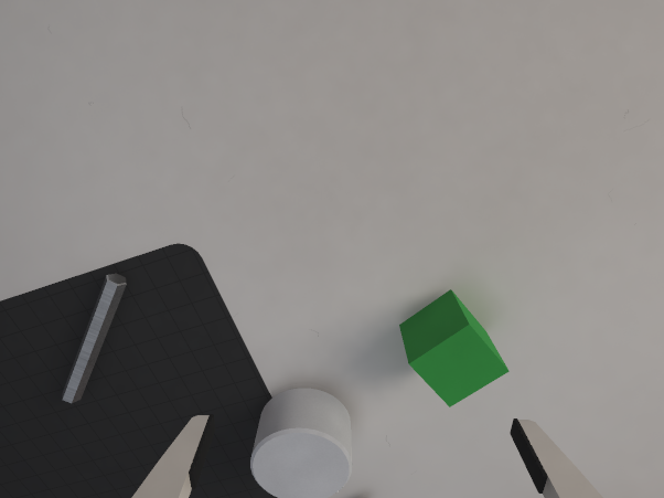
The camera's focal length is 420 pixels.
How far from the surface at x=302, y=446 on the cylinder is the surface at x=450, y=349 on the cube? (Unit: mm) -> 83 mm
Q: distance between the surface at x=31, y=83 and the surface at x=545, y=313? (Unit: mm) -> 240 mm
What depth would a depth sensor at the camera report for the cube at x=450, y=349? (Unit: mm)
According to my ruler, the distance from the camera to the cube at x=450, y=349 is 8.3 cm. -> 83 mm
